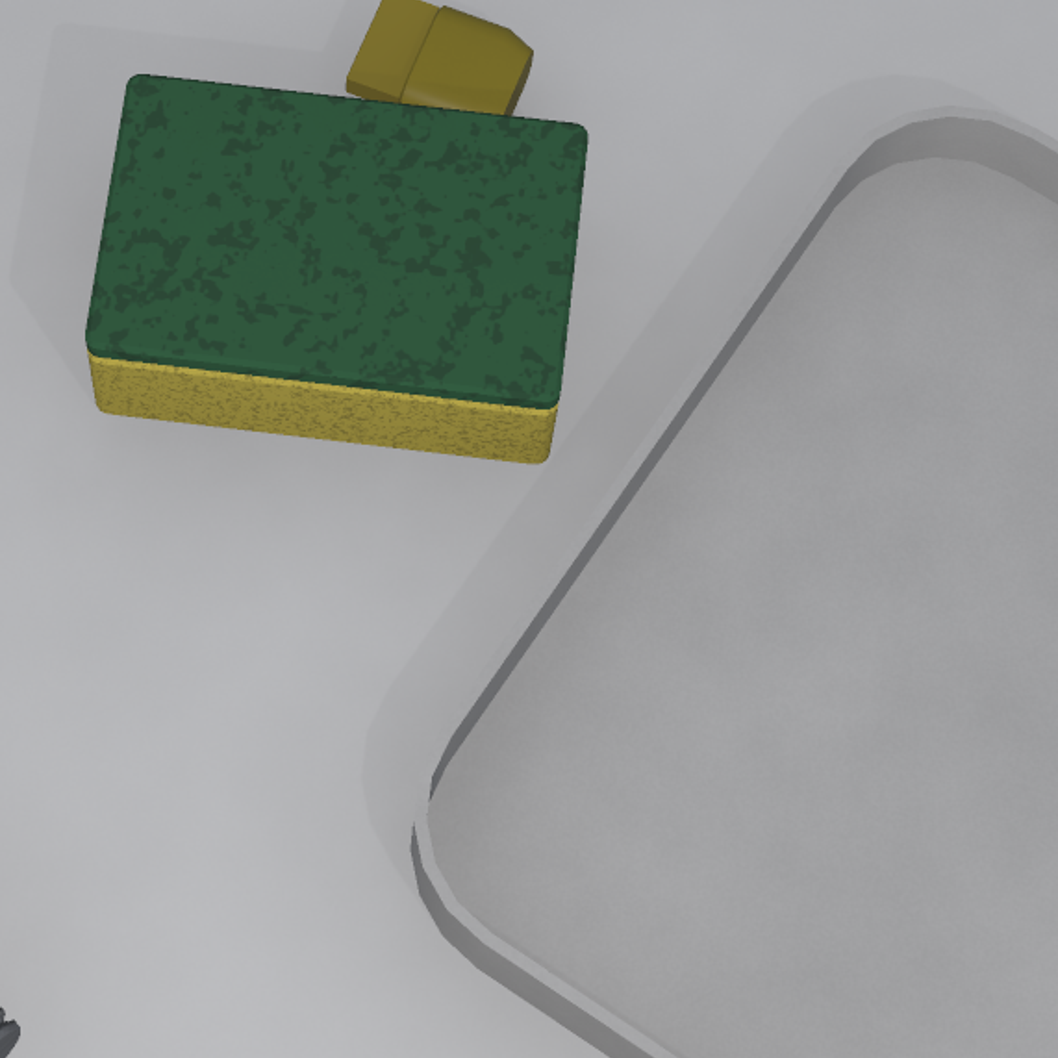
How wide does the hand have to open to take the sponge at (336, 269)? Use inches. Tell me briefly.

3.5 inches wide.

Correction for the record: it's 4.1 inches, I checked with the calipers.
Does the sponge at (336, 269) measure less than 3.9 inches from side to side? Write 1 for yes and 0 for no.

0

